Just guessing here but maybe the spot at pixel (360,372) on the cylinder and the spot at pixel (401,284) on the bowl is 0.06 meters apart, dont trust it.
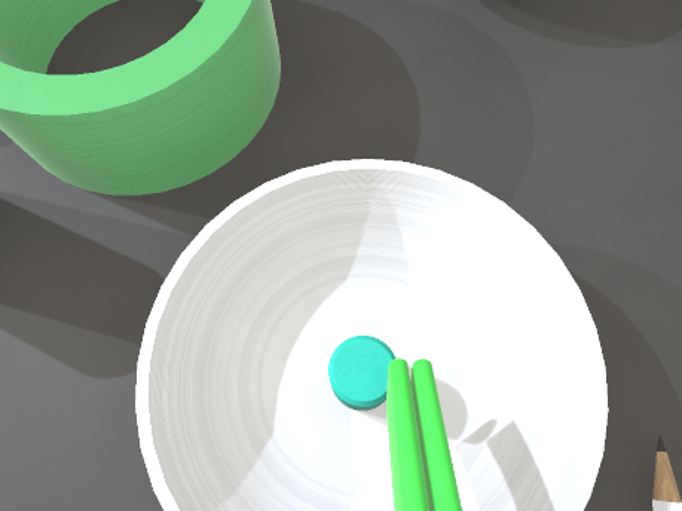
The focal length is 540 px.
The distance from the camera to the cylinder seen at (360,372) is 0.14 meters.
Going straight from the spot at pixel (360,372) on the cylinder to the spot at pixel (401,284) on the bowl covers 0.04 meters.
